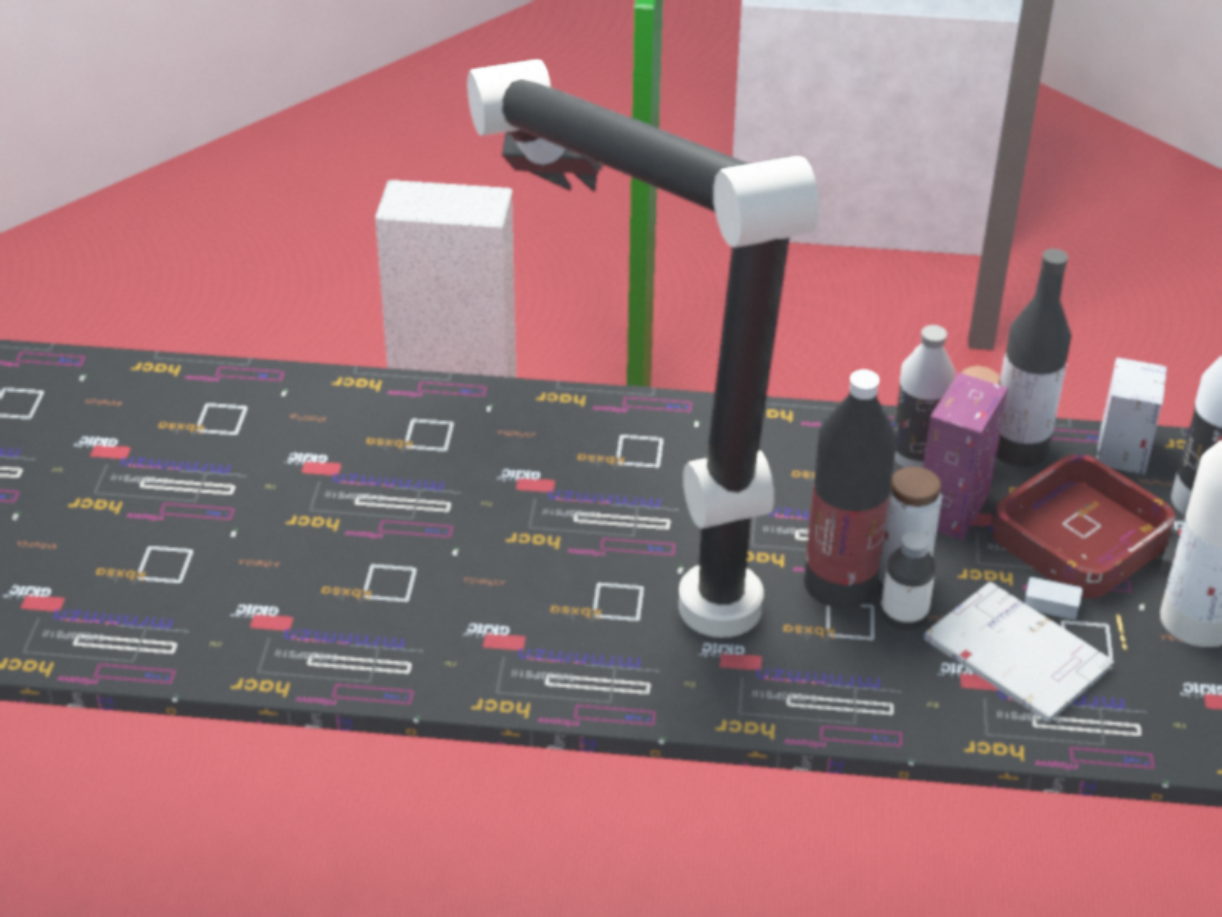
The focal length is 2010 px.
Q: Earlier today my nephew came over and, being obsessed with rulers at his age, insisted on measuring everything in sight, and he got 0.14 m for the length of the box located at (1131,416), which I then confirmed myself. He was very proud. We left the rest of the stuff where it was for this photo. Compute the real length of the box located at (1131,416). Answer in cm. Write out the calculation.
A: True span ~ 14.0 cm (as stated)
Answer: 14.0 cm
